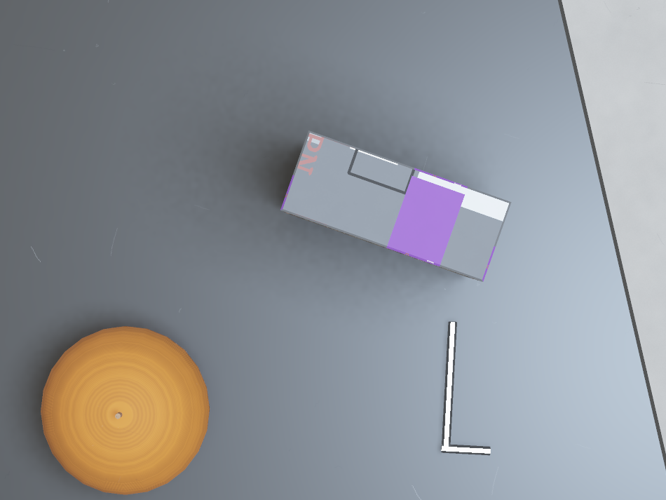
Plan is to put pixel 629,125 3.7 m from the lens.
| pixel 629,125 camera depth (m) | 2.11 |
